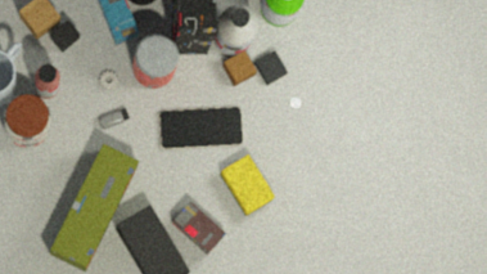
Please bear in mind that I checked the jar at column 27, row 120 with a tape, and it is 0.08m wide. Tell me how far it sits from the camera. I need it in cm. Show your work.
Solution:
True span = 8.0 cm (given)
Edge pixels: (4, 120), (49, 120)
Apparent span = 49 − 4 = 45 px
Focal length ≈ 2340 px
Distance = focal length × true span / apparent span = 2340 × 8.0 / 45 = 416.0 cm
